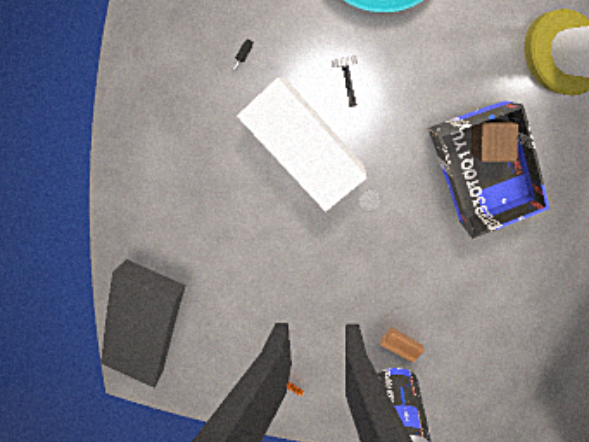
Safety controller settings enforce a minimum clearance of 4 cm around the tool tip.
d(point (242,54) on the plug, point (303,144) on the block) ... 11 cm.
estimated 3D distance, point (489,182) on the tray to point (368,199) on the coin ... 13 cm.
